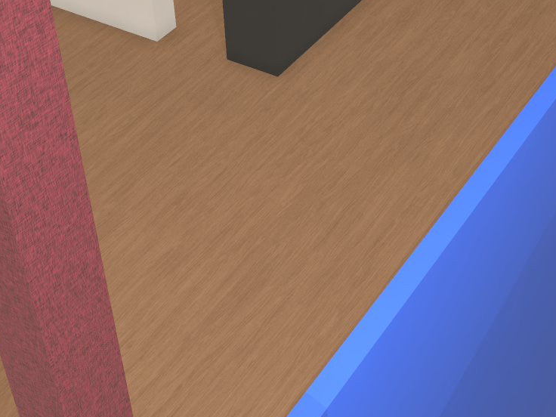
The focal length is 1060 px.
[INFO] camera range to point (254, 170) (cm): 256.3
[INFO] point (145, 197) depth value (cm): 250
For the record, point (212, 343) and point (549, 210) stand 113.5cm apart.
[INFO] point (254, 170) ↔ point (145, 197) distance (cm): 27
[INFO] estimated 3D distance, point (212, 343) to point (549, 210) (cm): 113.5
